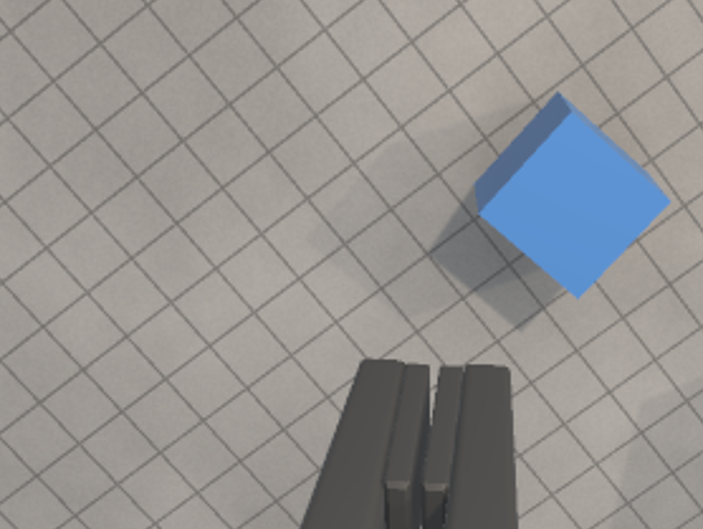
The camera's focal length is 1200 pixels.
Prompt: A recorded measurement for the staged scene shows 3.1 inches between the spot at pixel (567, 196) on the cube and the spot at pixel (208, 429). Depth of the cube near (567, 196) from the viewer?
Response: 7 inches

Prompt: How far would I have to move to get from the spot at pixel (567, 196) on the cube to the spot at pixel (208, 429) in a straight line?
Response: 3.1 inches

